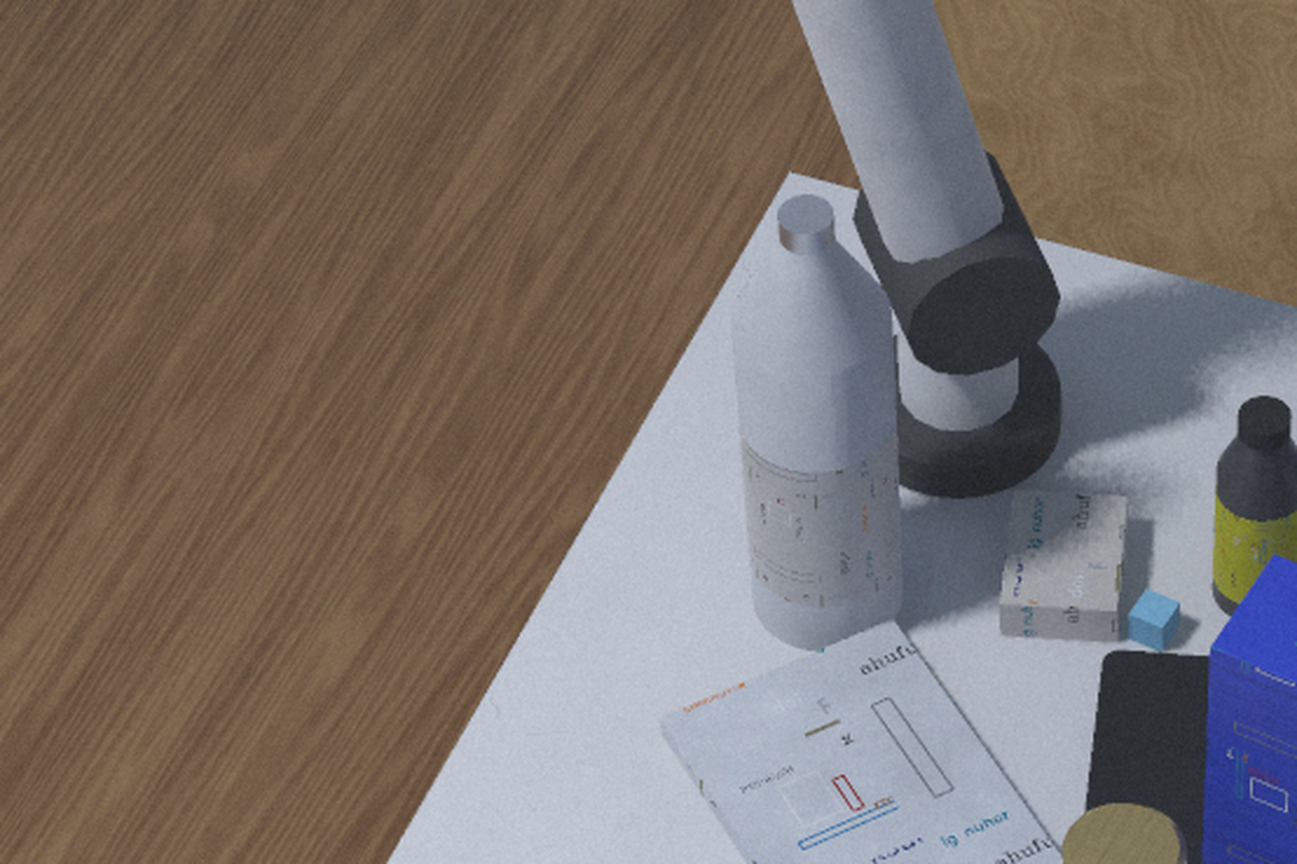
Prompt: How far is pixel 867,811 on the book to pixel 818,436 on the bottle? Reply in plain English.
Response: Roughly 0.21 metres in a straight line.

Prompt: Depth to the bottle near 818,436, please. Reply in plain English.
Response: Around 2.65 metres.

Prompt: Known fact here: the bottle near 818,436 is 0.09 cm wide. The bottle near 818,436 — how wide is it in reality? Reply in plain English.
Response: It looks closer to 0.09 metres, so I'd double-check that 0.09 cm.

